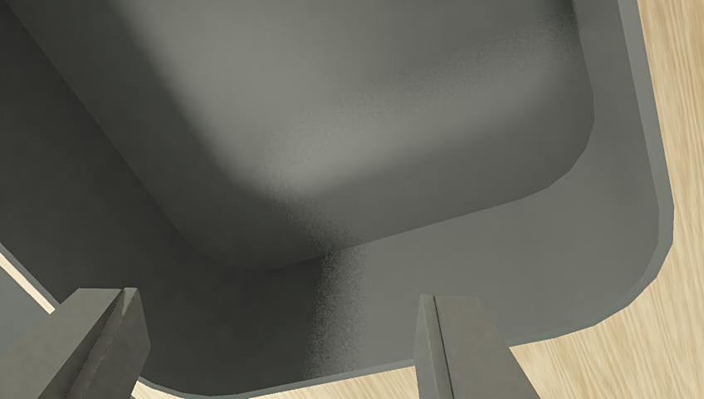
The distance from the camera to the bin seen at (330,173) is 0.25 m.
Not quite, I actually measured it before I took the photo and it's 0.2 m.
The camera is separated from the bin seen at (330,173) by 0.2 m.
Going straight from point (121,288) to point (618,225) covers 0.16 m.
